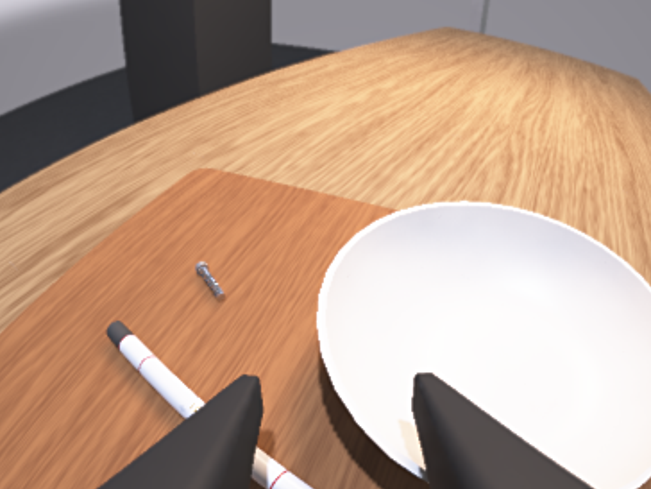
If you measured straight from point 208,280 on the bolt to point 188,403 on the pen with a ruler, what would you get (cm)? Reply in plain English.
Going straight from point 208,280 on the bolt to point 188,403 on the pen covers 8 centimetres.
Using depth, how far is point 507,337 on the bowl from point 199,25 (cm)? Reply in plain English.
Measured in 3D, the distance from point 507,337 on the bowl to point 199,25 is 118.5 centimetres.
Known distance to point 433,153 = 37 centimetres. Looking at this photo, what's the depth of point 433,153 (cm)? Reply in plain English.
In camera coordinates, point 433,153 has a depth of 37 centimetres.
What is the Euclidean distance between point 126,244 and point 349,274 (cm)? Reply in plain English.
The straight-line distance between point 126,244 and point 349,274 is 15.8 centimetres.
